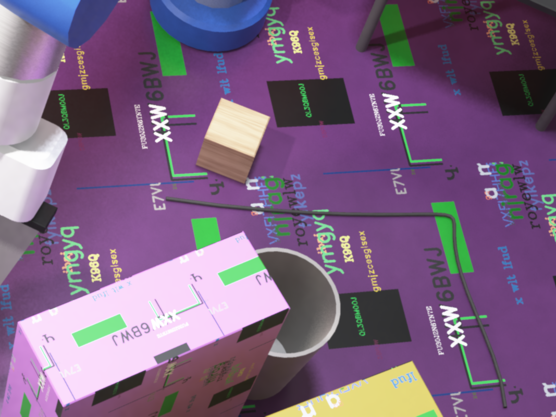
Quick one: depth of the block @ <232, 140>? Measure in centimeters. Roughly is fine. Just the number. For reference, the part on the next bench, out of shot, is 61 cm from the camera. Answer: 127
